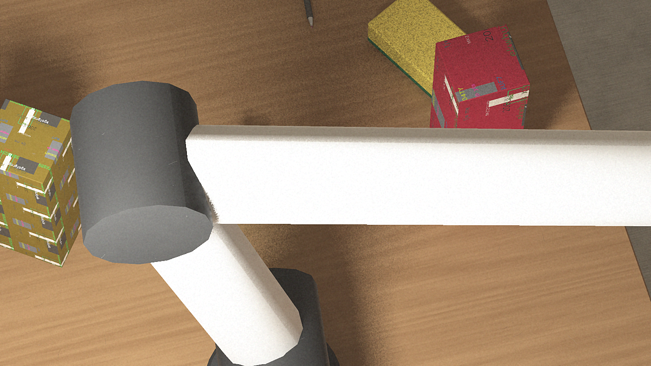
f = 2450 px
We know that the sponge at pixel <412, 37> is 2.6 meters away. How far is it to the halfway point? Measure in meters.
1.3 meters

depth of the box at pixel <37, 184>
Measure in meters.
about 2.35 meters

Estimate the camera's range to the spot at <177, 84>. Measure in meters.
about 2.61 meters

